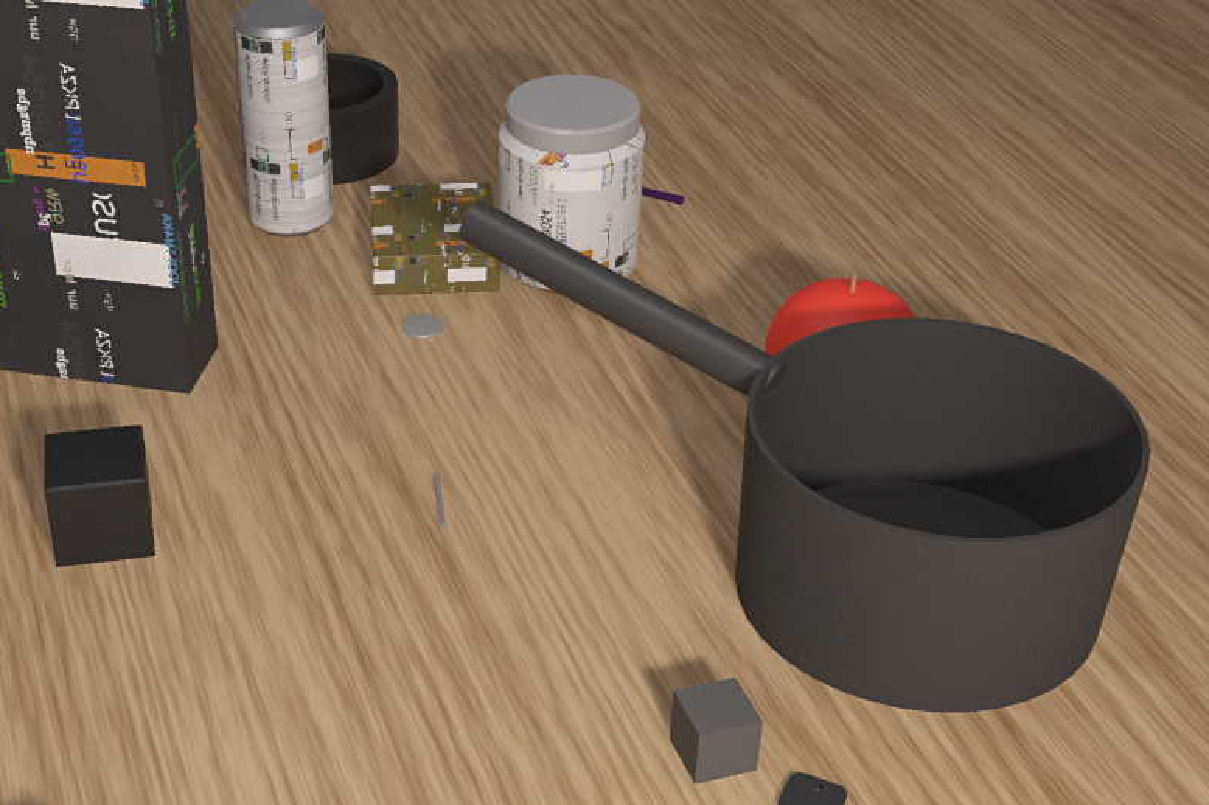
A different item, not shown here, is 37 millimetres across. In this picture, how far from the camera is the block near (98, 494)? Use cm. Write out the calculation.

Actual span ≈ 4.8 cm
Edges: (45, 501), (150, 490)
Span in the image = √((150 − 45)² + (501 − 490)²) = 106 px
Focal length ≈ 1900 px
Depth = focal length × actual span / span in the image = 1900 × 4.8 / 106 = 86.0 cm
